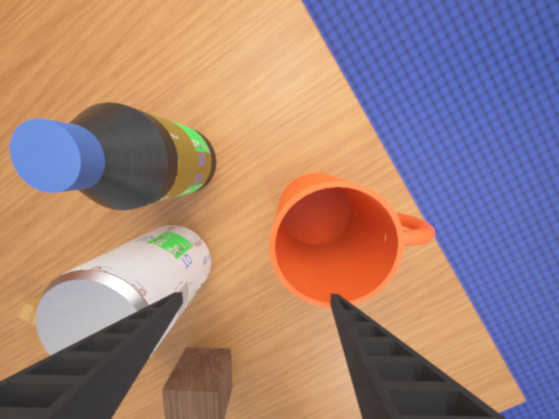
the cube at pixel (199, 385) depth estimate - 22.1 centimeters
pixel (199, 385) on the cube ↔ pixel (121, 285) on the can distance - 14.9 centimeters
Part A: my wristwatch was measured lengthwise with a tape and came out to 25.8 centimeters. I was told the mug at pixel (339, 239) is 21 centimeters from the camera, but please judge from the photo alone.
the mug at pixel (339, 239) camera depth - 22.2 centimeters
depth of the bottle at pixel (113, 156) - 11.5 centimeters
